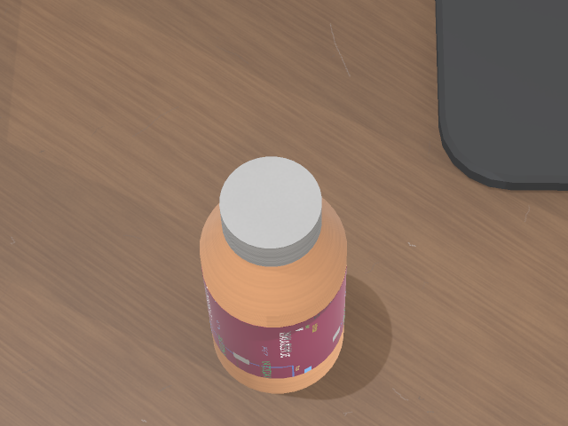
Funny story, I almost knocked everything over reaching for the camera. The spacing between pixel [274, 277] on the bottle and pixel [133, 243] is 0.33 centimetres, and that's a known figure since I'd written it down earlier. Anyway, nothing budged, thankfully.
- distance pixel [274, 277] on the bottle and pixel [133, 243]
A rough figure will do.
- 0.33 centimetres can't be right. It looks like about 11 centimetres.
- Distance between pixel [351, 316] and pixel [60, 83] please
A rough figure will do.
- 14 centimetres
